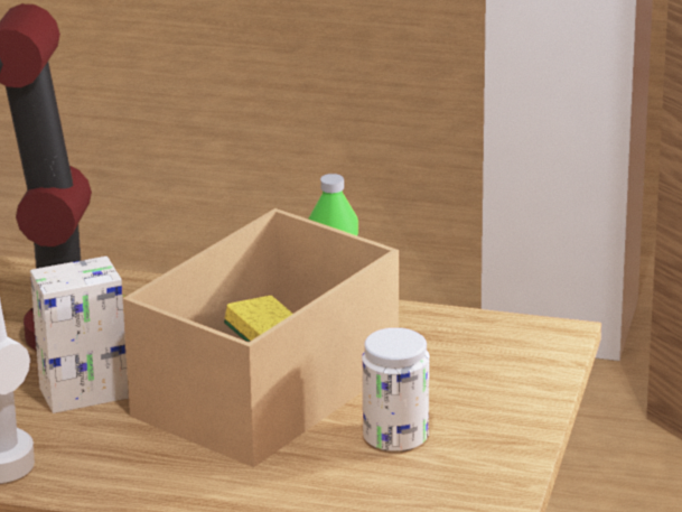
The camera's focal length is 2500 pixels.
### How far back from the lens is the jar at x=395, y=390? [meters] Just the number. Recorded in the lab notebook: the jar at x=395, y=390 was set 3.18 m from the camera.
3.18

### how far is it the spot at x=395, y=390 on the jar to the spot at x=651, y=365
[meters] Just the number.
2.02

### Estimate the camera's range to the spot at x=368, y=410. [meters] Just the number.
3.21

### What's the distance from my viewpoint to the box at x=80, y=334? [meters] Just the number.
3.29

